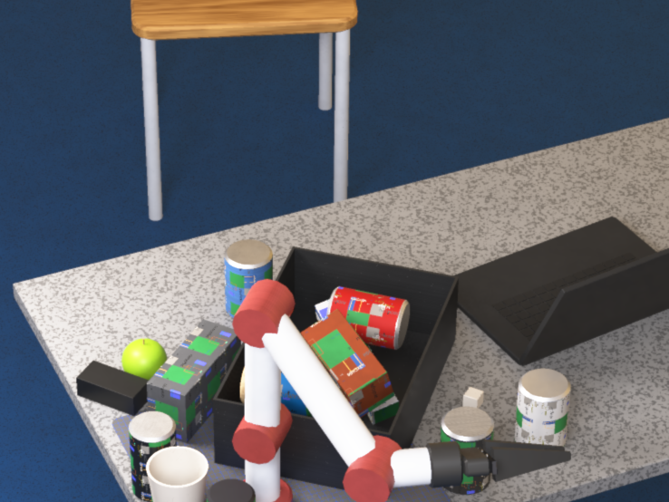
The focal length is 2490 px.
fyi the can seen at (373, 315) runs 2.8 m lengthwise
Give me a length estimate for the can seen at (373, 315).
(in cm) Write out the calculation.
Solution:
2.8 m can't be right, so I'll go by the picture.
Depth ≈ 363.0 cm
Opposite edges: (327, 309), (407, 326)
Size in pixels = √((407 - 327)² + (326 - 309)²) = 82 px
Actual size = depth · size in pixels / focal length = 363.0 · 82 / 2490 = 12.0 cm
